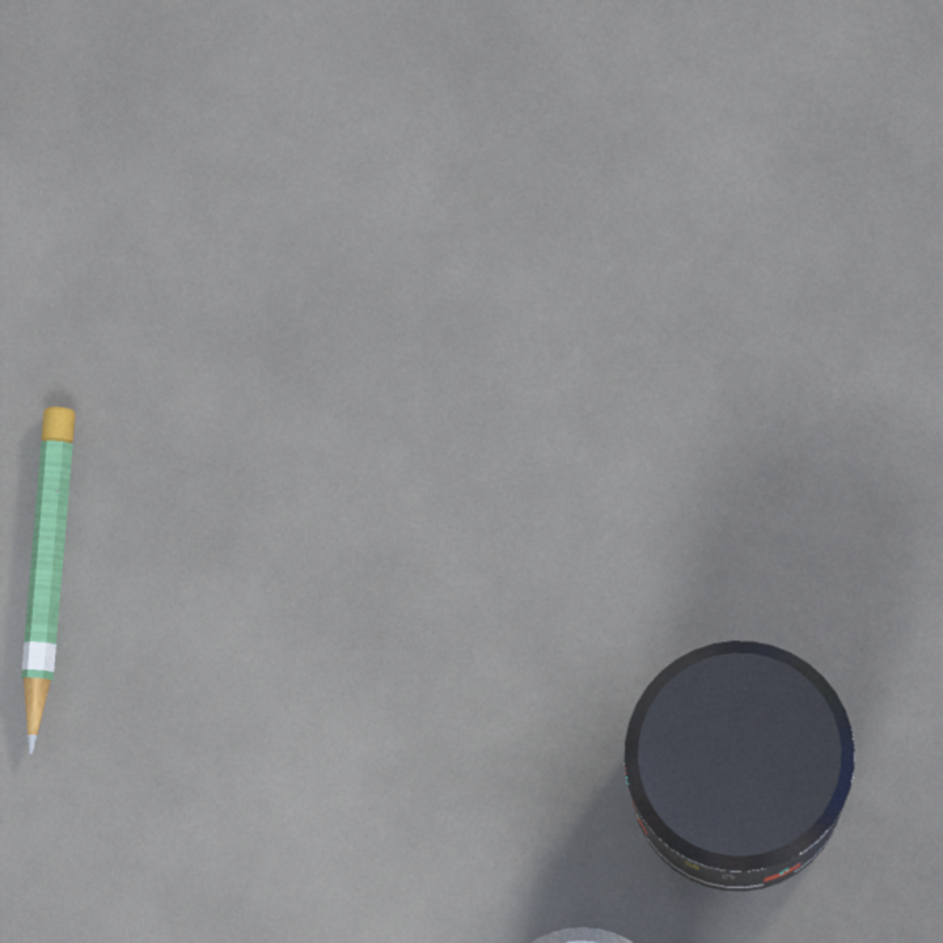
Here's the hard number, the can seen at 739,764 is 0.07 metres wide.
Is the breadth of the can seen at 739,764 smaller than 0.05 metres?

no

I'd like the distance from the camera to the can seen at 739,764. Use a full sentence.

The z-distance from the camera to the can seen at 739,764 is 1.39 metres.

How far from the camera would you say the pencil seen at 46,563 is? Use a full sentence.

The pencil seen at 46,563 has a depth from the camera of 1.53 metres.

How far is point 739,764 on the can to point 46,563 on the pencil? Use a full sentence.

From point 739,764 on the can to point 46,563 on the pencil it is 0.27 metres.

